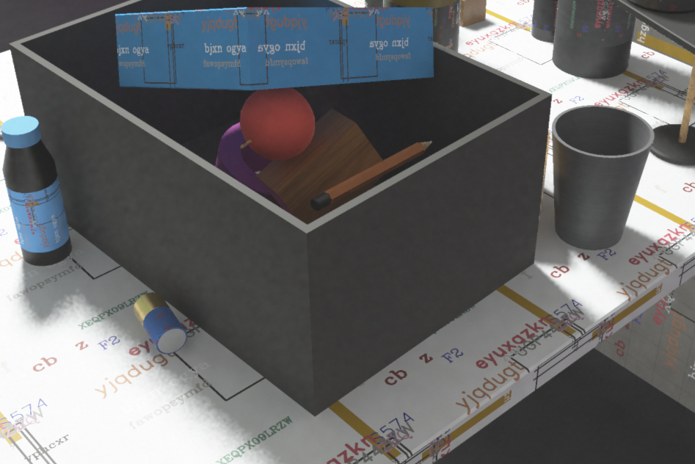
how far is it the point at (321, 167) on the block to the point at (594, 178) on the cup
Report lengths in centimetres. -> 23.4 cm
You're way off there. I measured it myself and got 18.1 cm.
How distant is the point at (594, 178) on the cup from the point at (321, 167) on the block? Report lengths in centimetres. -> 18.1 cm
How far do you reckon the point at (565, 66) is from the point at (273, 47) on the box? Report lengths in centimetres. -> 41.3 cm
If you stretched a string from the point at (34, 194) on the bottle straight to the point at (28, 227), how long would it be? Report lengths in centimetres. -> 2.8 cm
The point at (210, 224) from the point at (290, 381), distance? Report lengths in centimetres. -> 10.2 cm
